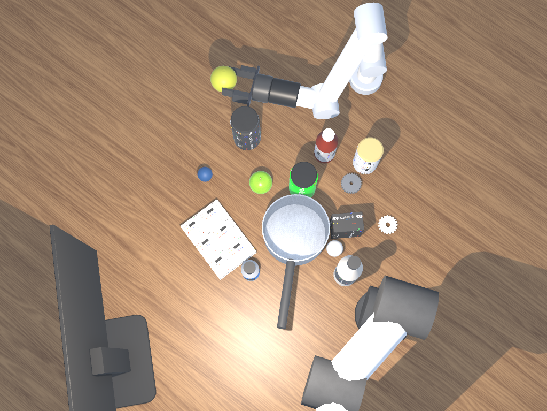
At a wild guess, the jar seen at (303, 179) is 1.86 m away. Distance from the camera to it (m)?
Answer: 1.71 m.
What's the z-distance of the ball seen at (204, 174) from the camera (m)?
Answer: 1.82 m.
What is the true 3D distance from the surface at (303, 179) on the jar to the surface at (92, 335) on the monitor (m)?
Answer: 0.61 m.
